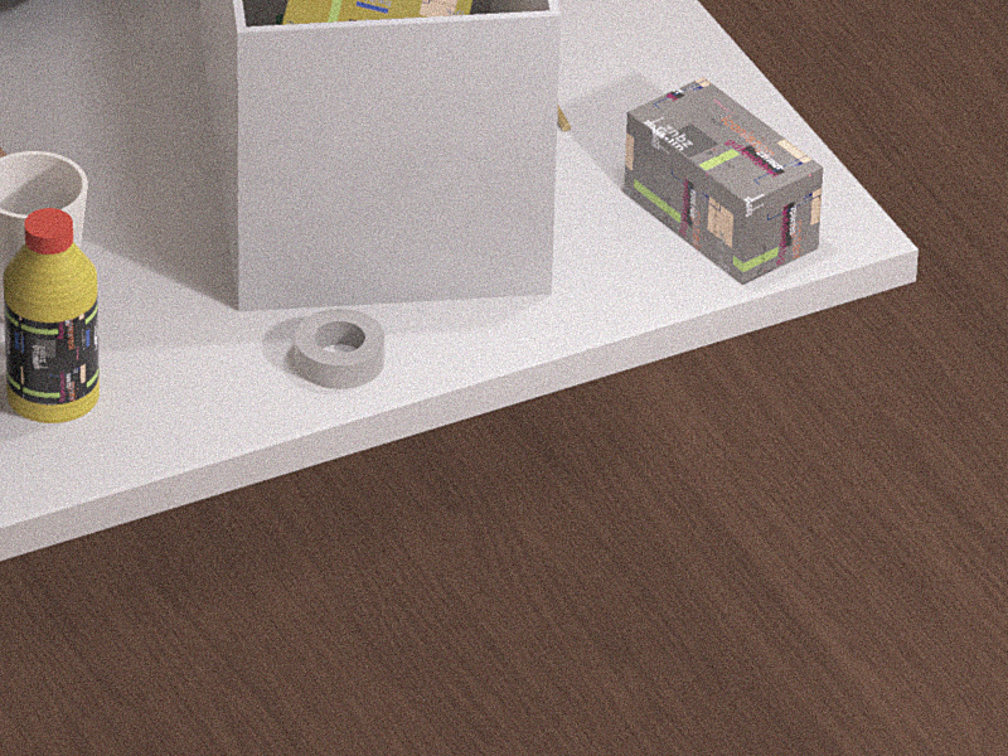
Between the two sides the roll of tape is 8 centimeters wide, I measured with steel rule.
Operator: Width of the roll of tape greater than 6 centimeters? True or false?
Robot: True.
